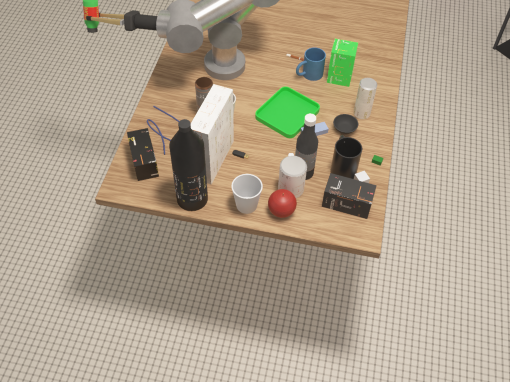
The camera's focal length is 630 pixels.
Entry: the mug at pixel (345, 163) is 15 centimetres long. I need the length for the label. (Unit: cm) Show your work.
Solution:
Actual size ≈ 15.0 cm (your figure)
No estimate is needed, so the answer is 15.0 cm.
